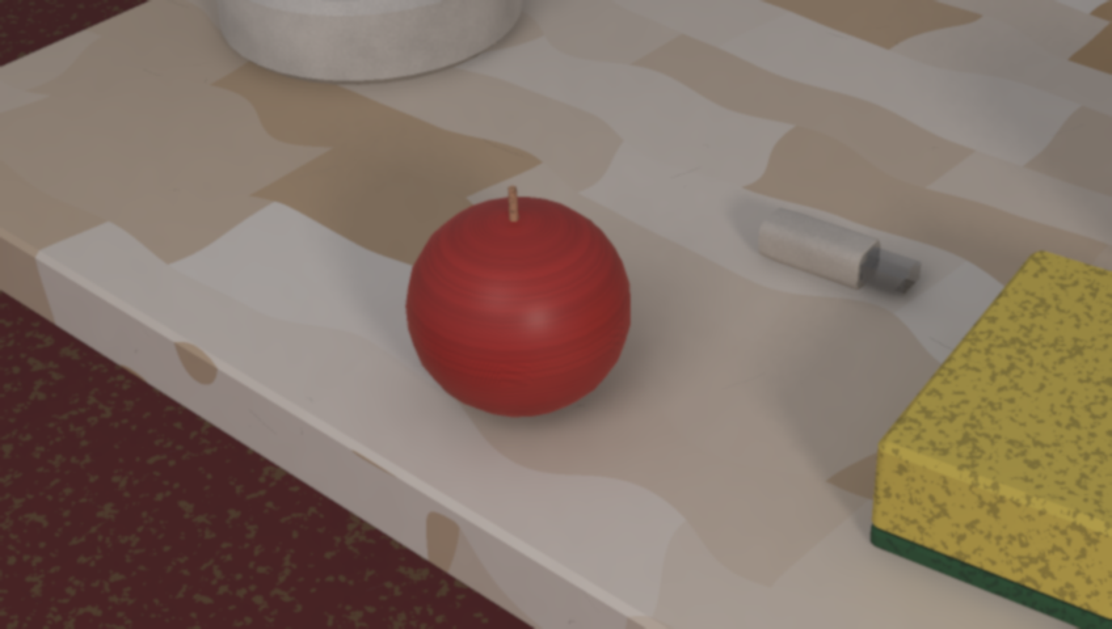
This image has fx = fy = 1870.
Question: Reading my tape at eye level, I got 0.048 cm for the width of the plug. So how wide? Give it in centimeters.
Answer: It looks closer to 1.7 cm, so I'd double-check that 0.048 cm.

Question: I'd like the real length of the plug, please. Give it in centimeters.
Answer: 5.2 cm

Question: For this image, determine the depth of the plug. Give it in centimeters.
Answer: 58.2 cm

